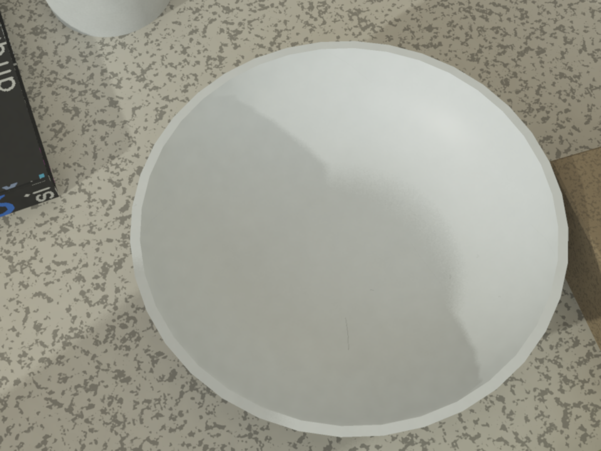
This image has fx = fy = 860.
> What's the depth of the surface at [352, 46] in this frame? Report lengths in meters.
0.293 meters.
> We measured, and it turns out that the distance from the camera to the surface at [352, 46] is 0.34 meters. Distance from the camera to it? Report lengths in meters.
0.34 meters.
